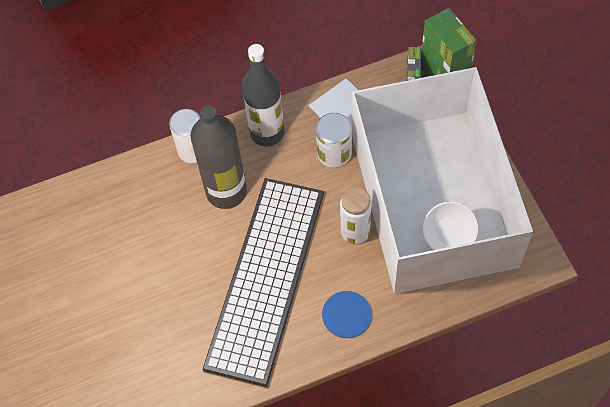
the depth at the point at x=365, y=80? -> 2.27 meters
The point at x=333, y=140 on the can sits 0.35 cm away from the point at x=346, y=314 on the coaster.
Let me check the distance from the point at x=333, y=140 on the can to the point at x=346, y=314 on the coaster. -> Roughly 0.35 meters. The 0.35 cm figure must have the wrong number or unit.
